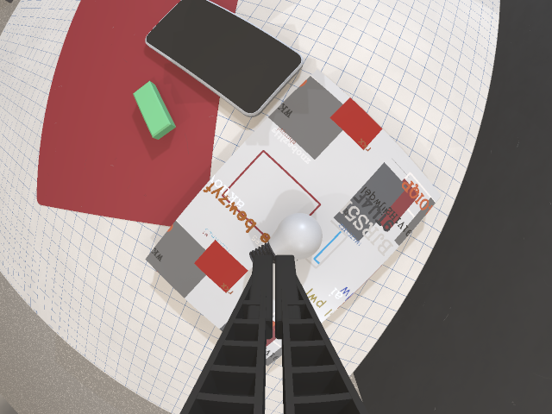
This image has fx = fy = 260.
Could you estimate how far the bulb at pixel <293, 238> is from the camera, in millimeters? About 168 mm.
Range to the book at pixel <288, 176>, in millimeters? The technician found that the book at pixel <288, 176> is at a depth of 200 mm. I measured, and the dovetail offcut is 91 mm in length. 200 mm.
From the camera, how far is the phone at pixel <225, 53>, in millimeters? About 207 mm.
